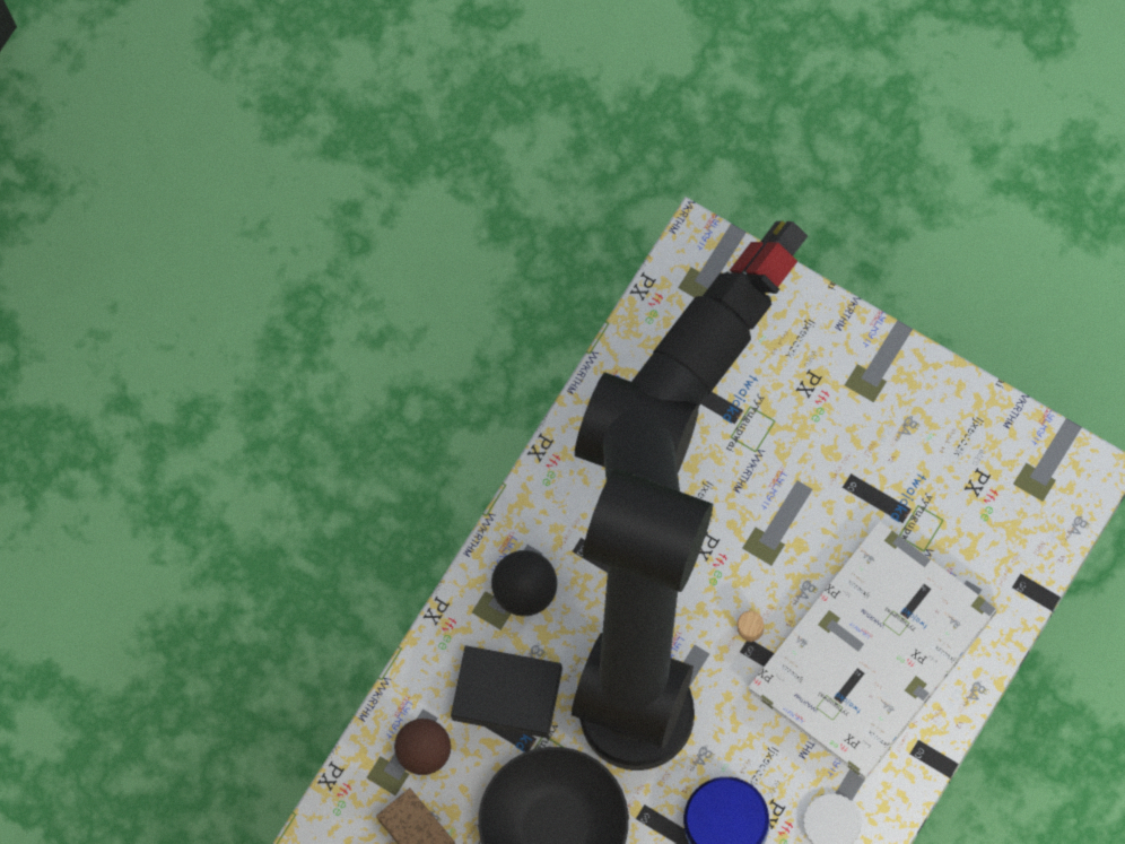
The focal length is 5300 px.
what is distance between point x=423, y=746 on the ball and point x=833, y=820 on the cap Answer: It comes to 1.4 ft.
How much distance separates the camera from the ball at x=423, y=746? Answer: About 17.3 ft from the camera.
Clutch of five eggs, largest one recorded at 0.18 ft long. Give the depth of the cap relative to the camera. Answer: It's 17.3 ft away.
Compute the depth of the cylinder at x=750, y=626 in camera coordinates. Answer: Somewhere near 17.4 ft.
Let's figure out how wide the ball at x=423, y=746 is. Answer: Close to 0.2 ft.
